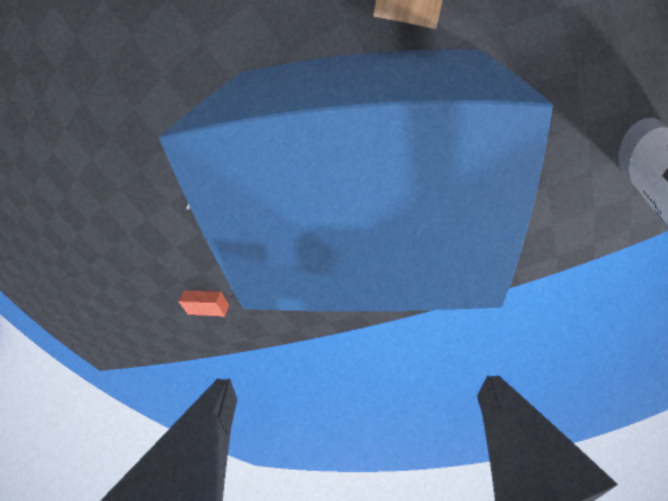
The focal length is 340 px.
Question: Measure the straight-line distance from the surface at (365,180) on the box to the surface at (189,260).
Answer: 23.9 centimeters.

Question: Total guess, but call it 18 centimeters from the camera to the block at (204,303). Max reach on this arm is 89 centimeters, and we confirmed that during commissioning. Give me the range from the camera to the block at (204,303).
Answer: 32 centimeters.

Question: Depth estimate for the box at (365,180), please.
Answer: 11.4 centimeters.

